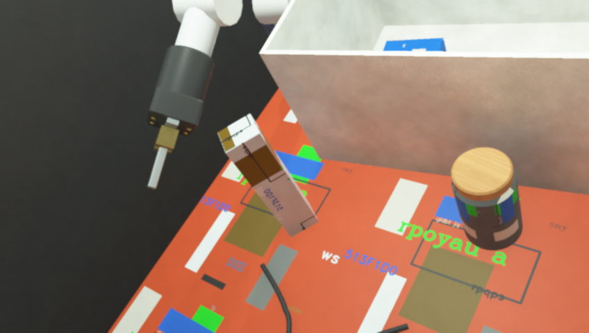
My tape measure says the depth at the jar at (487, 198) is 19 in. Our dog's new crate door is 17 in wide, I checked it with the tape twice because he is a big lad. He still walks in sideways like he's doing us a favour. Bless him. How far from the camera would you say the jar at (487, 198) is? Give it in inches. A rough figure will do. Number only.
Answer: 19
